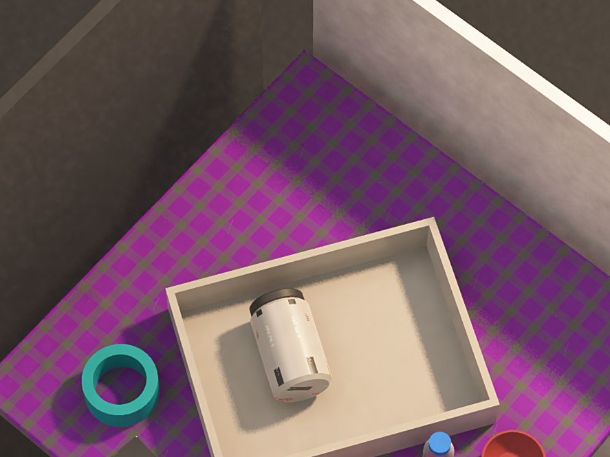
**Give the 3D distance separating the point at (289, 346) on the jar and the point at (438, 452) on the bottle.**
0.9ft or so.

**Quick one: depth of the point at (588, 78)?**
About 14.9ft.

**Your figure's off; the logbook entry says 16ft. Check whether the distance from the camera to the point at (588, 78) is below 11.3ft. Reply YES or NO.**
NO

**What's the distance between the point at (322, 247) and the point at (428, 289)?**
Straight line: 0.6ft.

